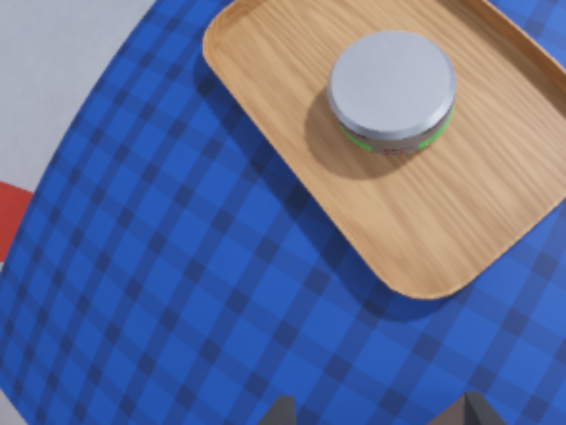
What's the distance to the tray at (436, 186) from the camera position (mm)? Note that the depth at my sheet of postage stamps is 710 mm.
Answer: 273
